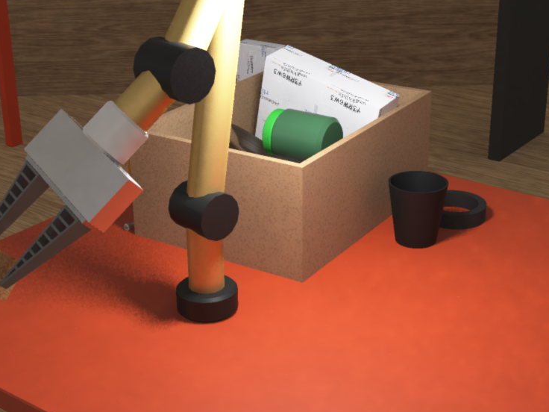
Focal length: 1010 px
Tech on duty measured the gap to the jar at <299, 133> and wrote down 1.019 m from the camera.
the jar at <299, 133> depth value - 1.019 m.
